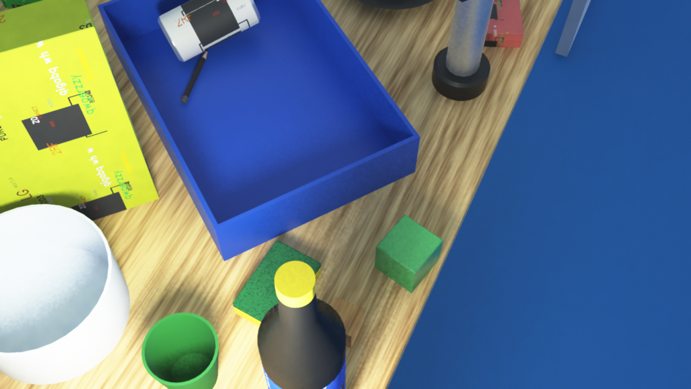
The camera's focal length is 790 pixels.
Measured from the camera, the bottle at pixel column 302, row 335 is 62.5 cm away.
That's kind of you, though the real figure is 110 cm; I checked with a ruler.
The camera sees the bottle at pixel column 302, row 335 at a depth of 110 cm.
